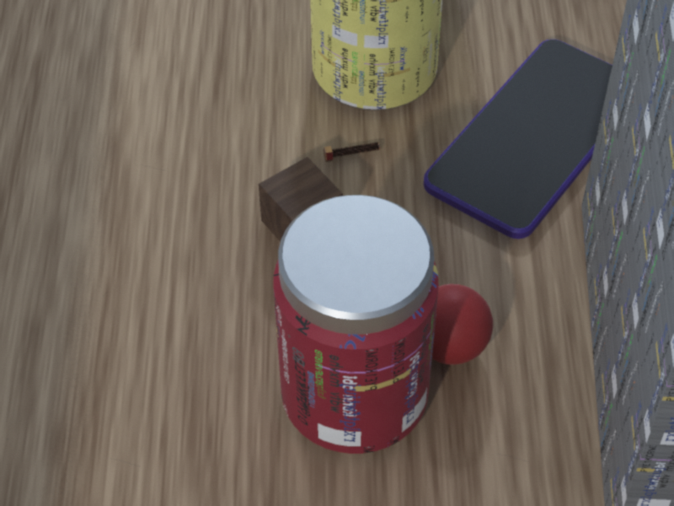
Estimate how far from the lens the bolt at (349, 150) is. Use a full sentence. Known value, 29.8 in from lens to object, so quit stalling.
The bolt at (349, 150) sits 29.8 in from the camera.

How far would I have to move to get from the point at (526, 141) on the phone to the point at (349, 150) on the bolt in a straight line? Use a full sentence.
A string stretched from the point at (526, 141) on the phone to the point at (349, 150) on the bolt would measure 3.9 in.

